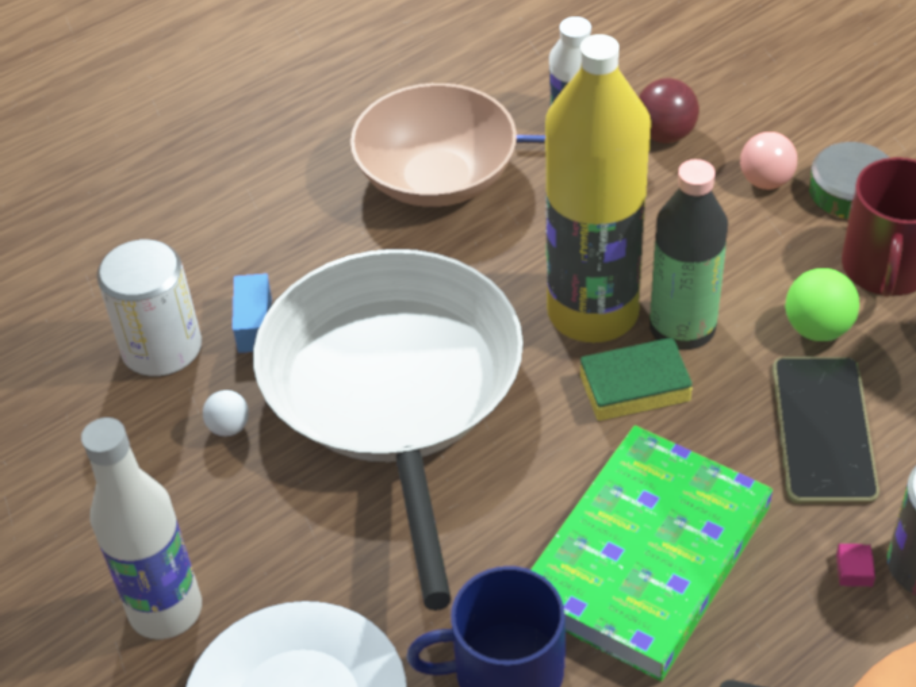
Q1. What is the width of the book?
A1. 0.14 metres

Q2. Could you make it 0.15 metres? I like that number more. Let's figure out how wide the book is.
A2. 0.14 metres

